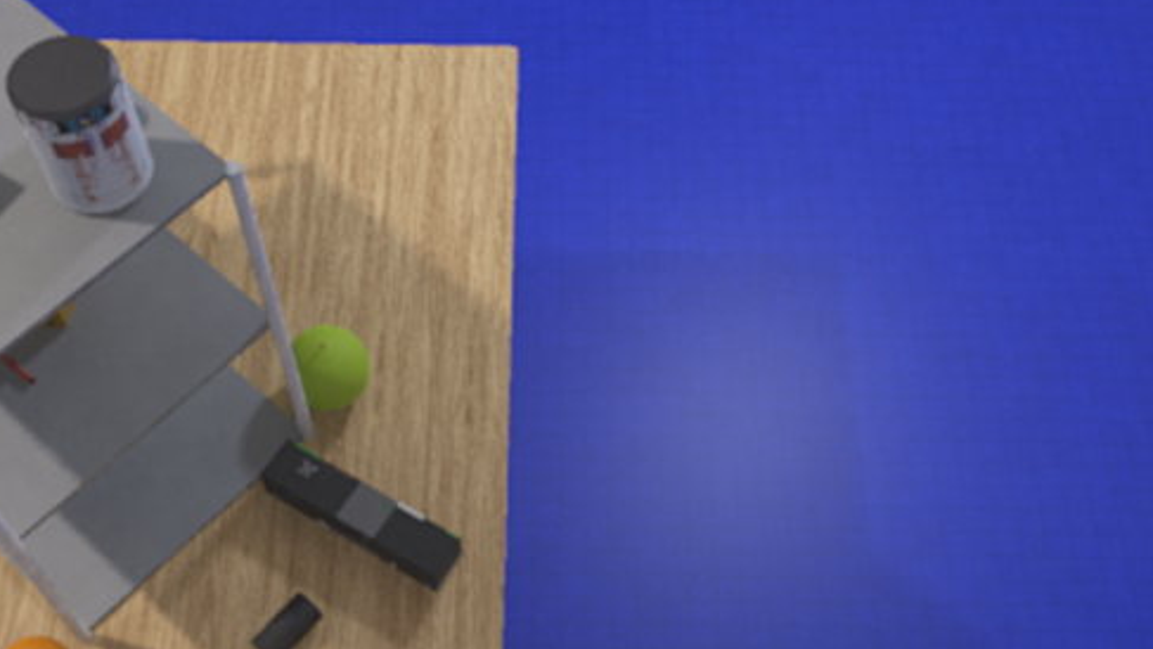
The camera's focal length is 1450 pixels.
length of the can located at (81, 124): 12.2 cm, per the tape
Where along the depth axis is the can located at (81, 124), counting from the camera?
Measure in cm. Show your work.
Real size ≈ 12.2 cm (from the question)
Edge pixels: (44, 42), (122, 207)
Size in pixels = √((122 - 44)² + (207 - 42)²) = 183 px
Depth = focal length · real size / size in pixels = 1450 · 12.2 / 183 = 96.7 cm
